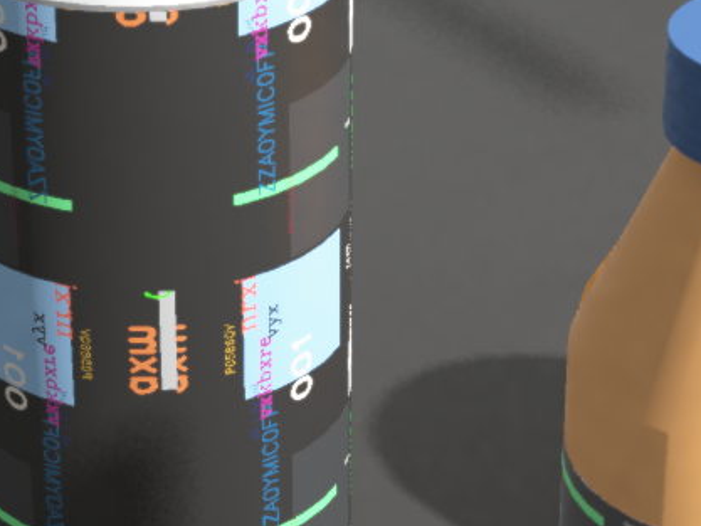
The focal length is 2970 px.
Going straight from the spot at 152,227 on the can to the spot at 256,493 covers 54 mm.
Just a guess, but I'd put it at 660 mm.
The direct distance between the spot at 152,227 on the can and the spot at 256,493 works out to 54 mm.
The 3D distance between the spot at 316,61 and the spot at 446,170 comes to 197 mm.
